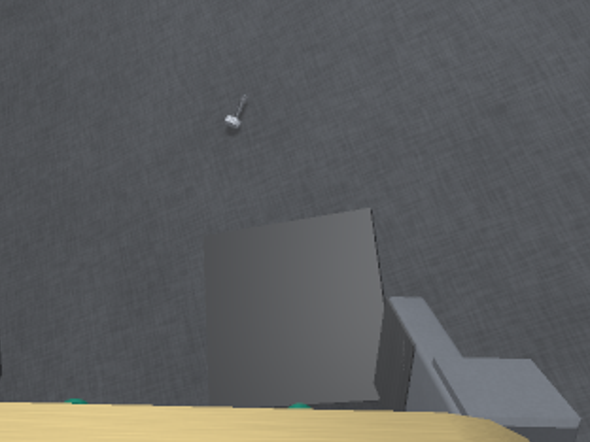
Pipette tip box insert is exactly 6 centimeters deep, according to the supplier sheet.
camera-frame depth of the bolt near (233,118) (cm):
38.4
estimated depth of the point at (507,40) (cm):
36
